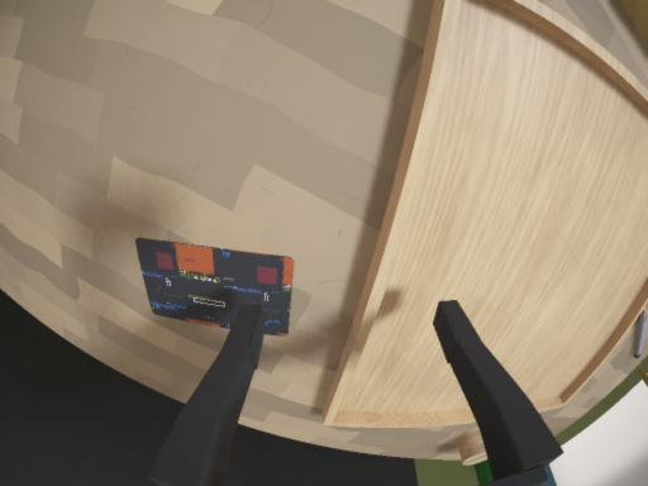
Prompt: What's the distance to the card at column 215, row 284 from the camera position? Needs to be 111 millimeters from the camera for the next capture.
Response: ~146 millimeters.

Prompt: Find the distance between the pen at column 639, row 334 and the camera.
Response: ~174 millimeters.

